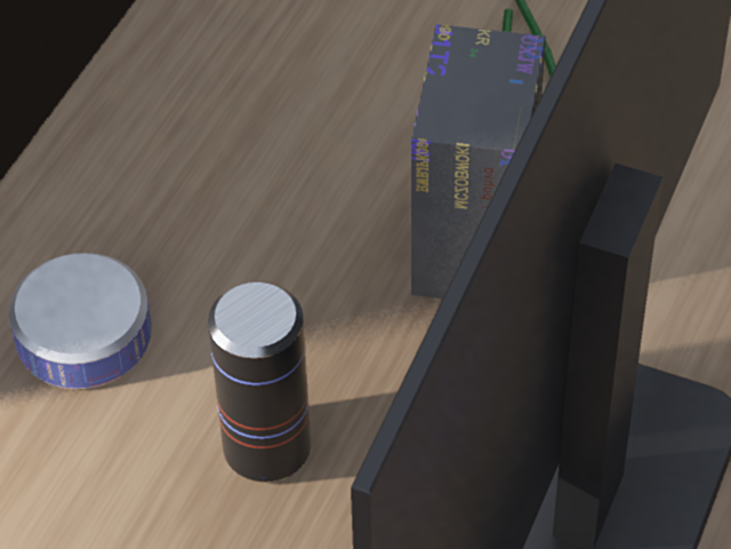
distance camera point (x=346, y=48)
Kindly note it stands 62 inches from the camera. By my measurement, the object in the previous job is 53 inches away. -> Based on your figure, 62 inches.
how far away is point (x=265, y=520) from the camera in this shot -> 52.7 inches from the camera.
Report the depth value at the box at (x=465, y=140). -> 52 inches from the camera.
